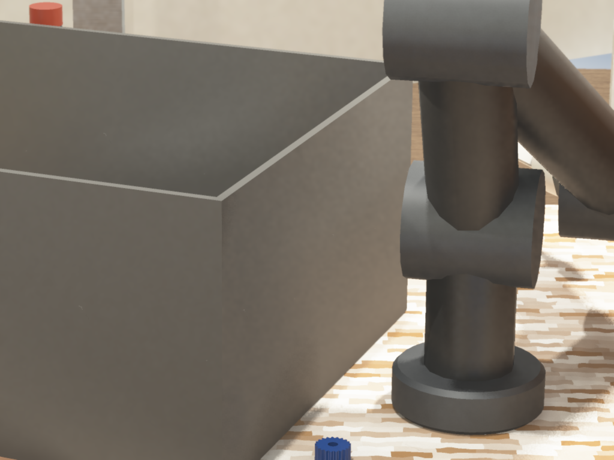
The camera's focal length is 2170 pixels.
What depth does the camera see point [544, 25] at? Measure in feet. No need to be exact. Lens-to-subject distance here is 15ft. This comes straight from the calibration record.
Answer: 15ft
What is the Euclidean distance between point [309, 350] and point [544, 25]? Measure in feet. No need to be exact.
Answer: 11ft
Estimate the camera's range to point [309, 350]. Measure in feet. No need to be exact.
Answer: 4ft
